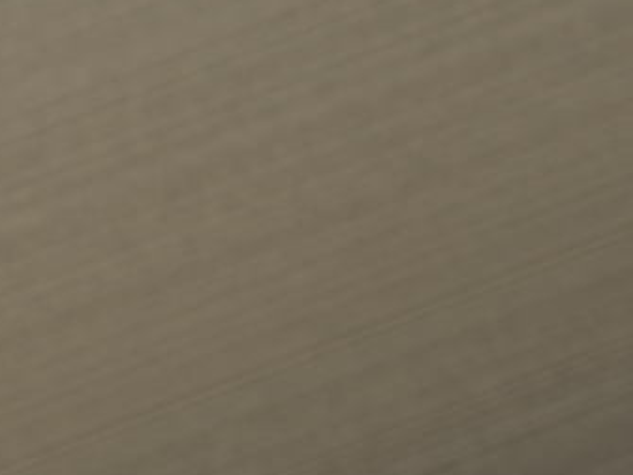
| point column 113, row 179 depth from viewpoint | 34.1cm |
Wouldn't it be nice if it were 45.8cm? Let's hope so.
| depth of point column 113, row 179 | 34.1cm |
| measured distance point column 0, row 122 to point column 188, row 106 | 2.1cm |
